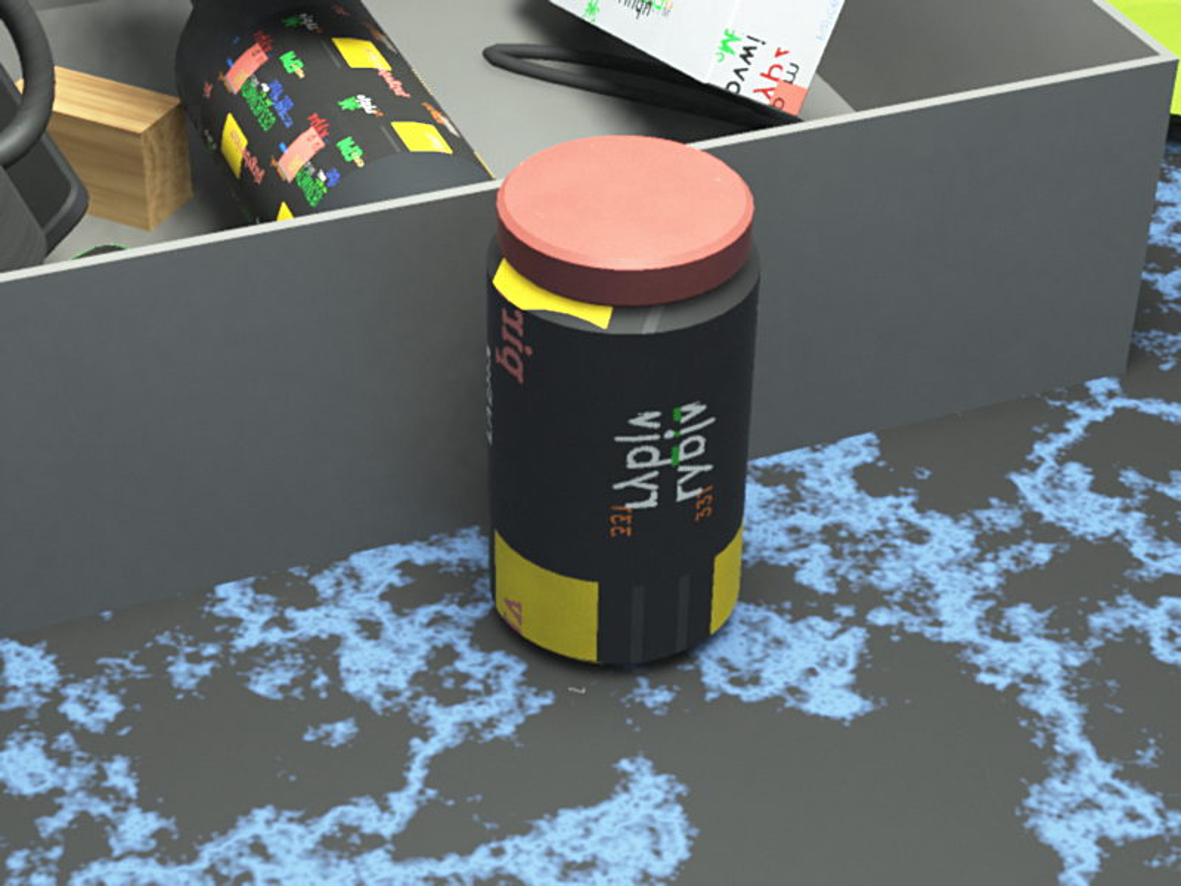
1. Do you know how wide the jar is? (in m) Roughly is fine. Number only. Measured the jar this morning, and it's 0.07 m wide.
0.07
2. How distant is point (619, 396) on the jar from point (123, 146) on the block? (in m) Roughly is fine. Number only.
0.29
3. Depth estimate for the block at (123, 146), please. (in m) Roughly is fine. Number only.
0.85
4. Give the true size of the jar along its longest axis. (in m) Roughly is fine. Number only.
0.14
